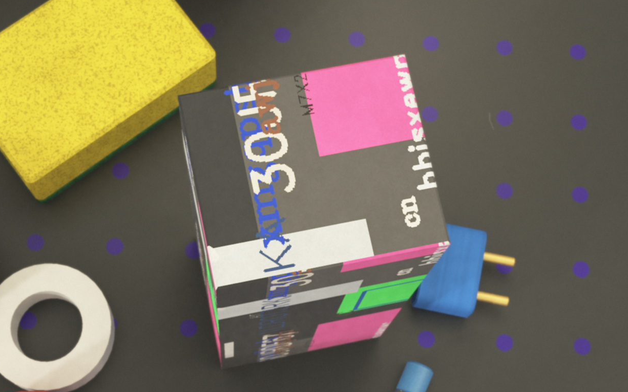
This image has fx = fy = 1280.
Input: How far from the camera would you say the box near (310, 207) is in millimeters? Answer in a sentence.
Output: In camera coordinates, the box near (310, 207) has a depth of 401 mm.
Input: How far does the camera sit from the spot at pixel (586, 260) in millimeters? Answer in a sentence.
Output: Along the camera's viewing axis, the spot at pixel (586, 260) is 614 mm out.
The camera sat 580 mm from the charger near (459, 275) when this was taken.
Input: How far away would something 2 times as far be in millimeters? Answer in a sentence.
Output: That would be 1160 mm.
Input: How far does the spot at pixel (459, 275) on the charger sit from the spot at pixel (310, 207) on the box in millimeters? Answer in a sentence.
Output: The vector from the spot at pixel (310, 207) on the box to the spot at pixel (459, 275) on the charger has a length of 197 mm.
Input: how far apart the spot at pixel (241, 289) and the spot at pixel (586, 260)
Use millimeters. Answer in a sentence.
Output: Going straight from the spot at pixel (241, 289) to the spot at pixel (586, 260) covers 259 mm.
